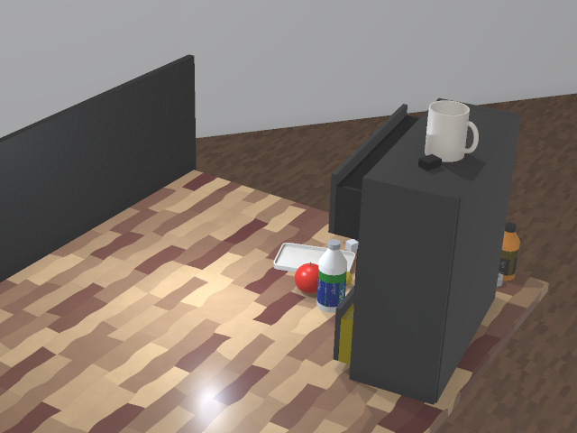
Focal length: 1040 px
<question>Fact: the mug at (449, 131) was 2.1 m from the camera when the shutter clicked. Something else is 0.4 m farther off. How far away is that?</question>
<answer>2.5 m</answer>
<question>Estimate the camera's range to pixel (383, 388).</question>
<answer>2.26 m</answer>
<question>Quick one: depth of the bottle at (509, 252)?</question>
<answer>2.63 m</answer>
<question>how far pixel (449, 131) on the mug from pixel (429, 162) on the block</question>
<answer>0.08 m</answer>
